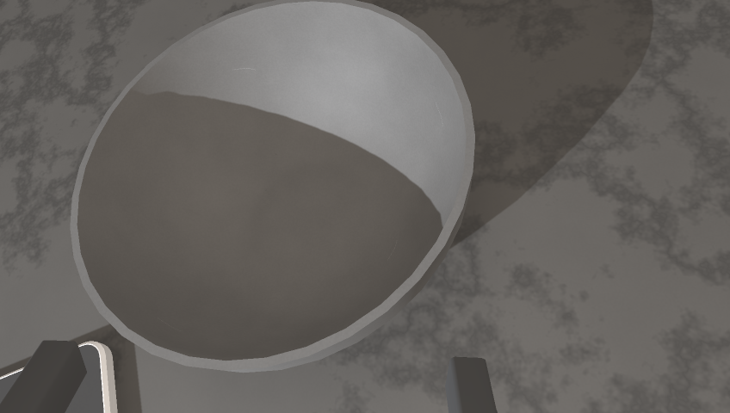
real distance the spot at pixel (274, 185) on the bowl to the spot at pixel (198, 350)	3.8 inches
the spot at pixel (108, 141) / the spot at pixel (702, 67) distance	10.4 inches
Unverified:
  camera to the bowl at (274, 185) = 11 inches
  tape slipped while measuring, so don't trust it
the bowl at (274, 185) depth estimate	10.6 inches
